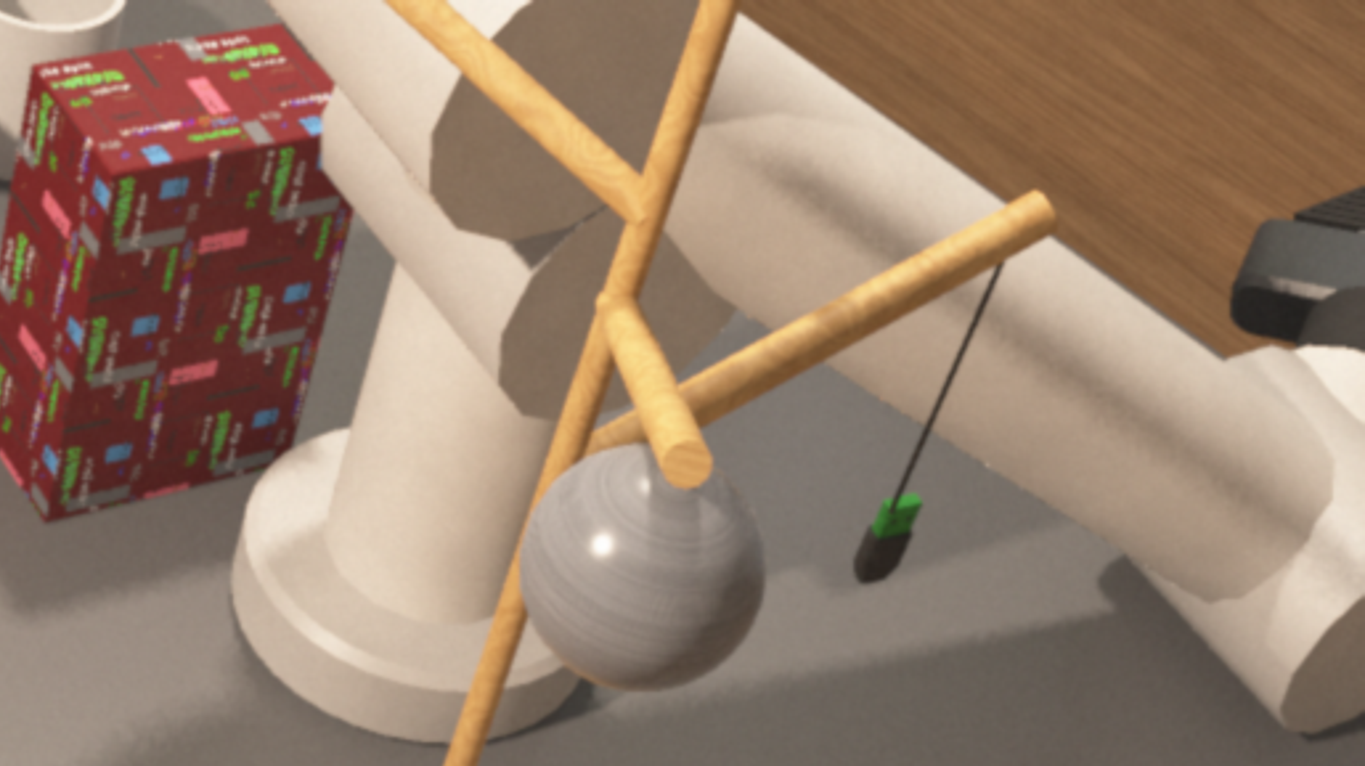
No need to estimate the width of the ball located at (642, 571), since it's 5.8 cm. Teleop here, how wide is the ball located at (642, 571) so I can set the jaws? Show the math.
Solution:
Physical span = 5.8 cm (from the question)
So the width is 5.8 cm.
